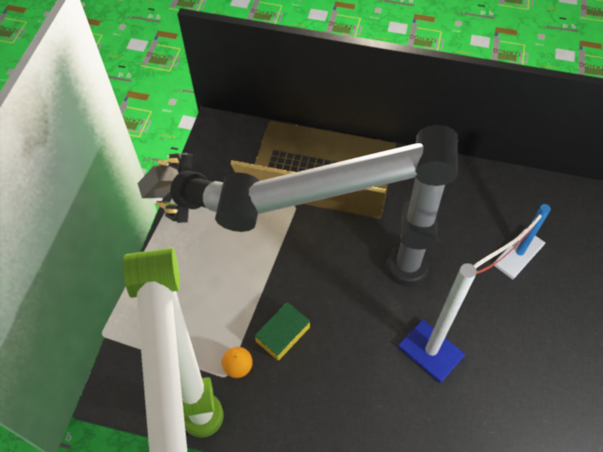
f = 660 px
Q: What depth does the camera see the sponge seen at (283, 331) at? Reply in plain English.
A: About 140 centimeters from the camera.
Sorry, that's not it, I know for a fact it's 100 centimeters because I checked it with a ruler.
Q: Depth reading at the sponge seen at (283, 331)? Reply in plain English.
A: The stated value is 100 centimeters.
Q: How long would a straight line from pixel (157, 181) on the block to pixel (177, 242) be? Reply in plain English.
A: It comes to 20 centimeters.
